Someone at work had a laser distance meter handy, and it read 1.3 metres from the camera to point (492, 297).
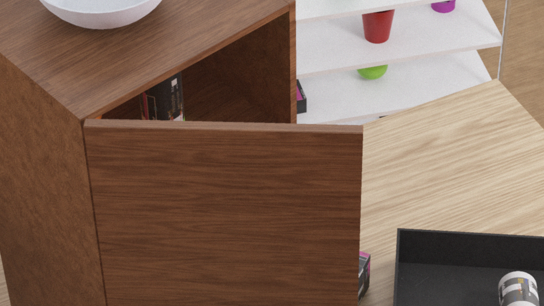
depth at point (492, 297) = 1.3 metres.
